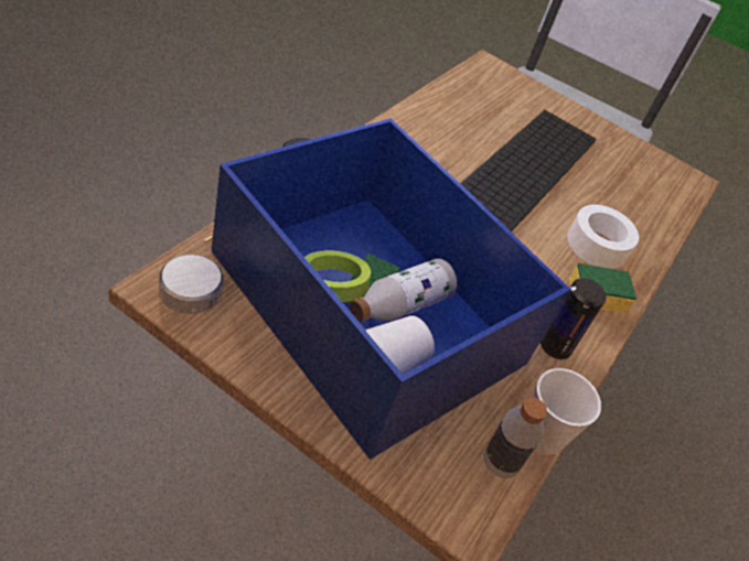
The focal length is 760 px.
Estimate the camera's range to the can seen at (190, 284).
1035 mm.
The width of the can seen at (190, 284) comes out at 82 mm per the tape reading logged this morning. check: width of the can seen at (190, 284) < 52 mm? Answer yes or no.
No.
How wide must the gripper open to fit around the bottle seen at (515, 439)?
50 mm.
